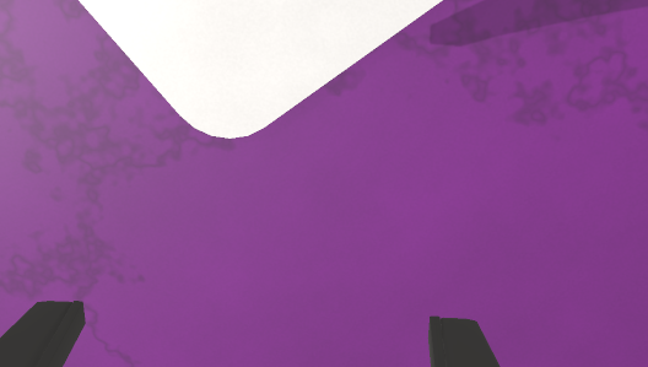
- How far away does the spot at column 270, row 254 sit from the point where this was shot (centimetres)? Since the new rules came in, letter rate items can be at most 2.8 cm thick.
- The camera is 24.1 cm from the spot at column 270, row 254.
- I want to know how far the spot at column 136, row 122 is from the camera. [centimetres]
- About 22.6 cm.
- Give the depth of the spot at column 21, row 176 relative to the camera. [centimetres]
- The depth is 23.7 cm.
